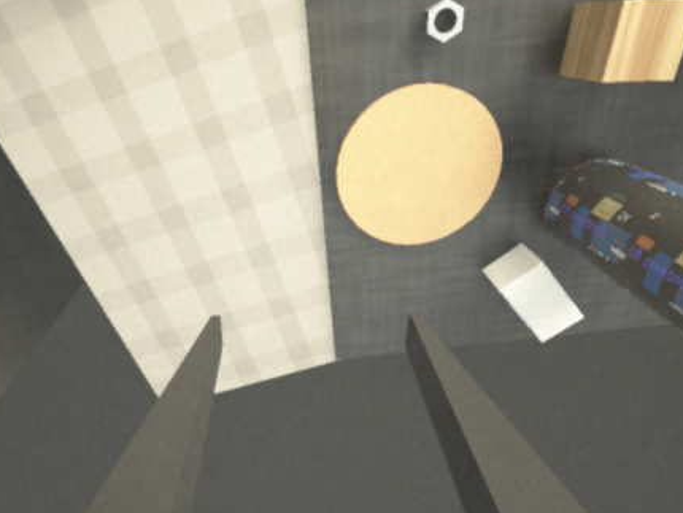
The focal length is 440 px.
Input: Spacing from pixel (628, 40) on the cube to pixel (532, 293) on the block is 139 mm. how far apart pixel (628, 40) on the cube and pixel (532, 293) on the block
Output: 139 mm
